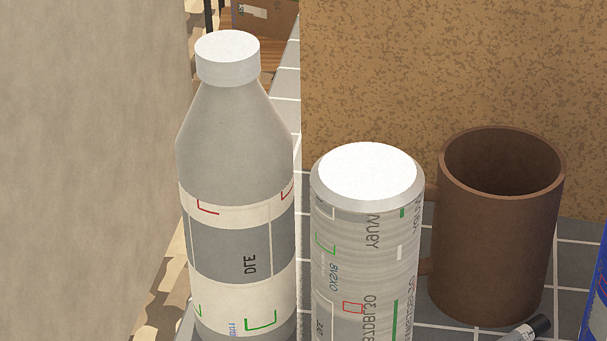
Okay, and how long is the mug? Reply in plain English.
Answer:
It's about 11.4 centimeters long.
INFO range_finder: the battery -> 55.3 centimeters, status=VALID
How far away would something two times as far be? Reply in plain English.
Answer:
It works out to 110.6 centimeters.
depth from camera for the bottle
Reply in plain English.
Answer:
48.8 centimeters from the camera.
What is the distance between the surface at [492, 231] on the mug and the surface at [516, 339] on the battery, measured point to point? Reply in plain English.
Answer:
I get 6.6 centimeters.
